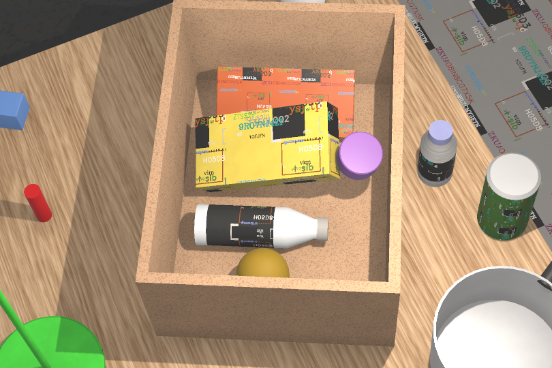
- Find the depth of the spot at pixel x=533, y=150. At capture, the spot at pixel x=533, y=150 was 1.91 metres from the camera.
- 1.91 metres
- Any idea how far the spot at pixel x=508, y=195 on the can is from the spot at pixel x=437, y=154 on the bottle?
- approx. 0.1 metres
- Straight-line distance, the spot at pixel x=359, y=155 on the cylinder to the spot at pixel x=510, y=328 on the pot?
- approx. 0.23 metres
